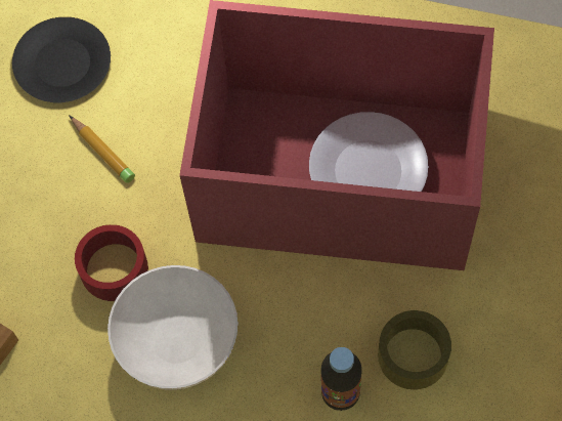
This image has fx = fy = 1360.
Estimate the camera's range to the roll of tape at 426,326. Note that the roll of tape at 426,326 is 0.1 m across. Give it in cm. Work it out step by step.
Physical span: about 10.0 cm (from the question)
Endpoints: (379, 341), (448, 358)
Apparent span = sqrt((448 - 379)^2 + (358 - 341)^2) = 71 px
Depth = focal length * physical span / apparent span = 1360 * 10.0 / 71 = 191.5 cm
